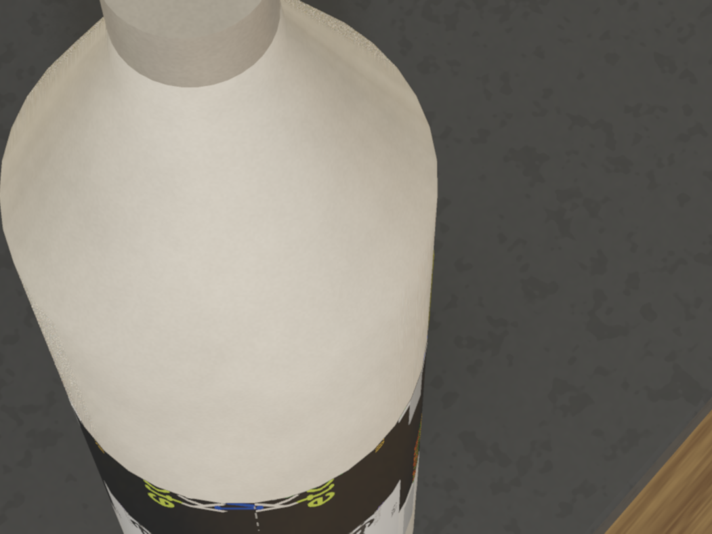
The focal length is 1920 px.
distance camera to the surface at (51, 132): 36.1 centimeters
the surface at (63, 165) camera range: 35.6 centimeters
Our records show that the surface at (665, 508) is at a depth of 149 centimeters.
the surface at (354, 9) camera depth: 70.3 centimeters
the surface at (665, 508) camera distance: 149 centimeters
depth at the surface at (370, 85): 38.3 centimeters
